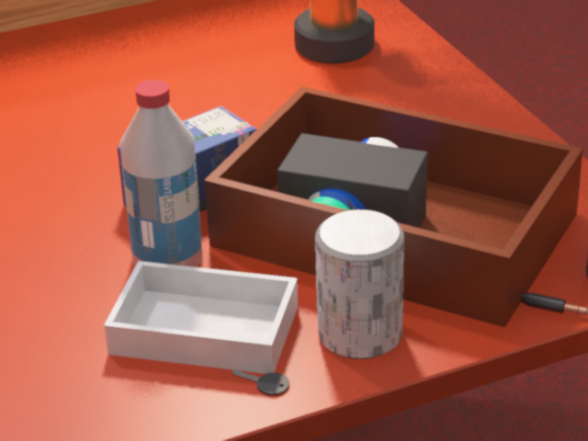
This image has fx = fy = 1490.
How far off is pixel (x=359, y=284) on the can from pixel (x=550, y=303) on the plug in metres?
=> Approximately 0.2 meters.
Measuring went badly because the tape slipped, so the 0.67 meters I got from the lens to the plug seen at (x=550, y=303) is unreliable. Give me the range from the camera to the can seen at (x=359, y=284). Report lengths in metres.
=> Approximately 1.23 meters.
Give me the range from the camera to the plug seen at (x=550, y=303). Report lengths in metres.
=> Approximately 1.32 meters.
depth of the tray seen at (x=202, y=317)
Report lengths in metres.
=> Approximately 1.33 meters.
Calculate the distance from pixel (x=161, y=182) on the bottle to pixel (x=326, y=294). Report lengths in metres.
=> Approximately 0.19 meters.
